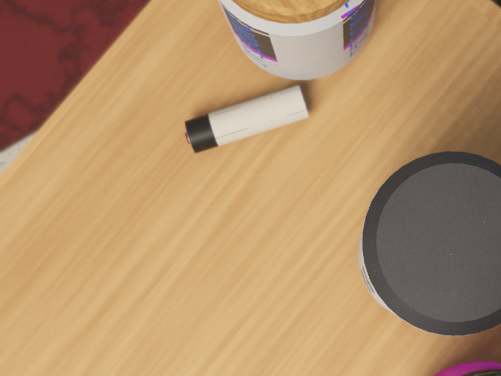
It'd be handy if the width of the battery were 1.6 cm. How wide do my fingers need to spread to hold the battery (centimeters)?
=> approx. 1.4 cm
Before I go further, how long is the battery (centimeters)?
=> approx. 5.1 cm
